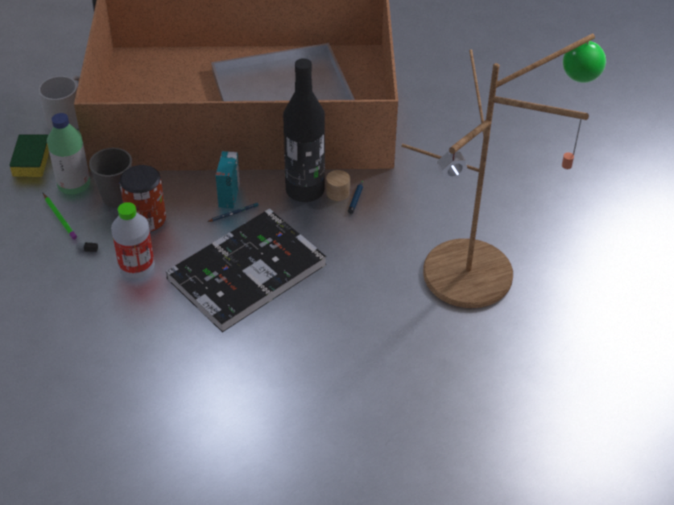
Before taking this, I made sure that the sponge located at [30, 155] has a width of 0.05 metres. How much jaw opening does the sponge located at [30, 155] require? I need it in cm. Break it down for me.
Physical span ≈ 5.0 cm (from the question)
There's nothing to calculate: the width is 5.0 cm.
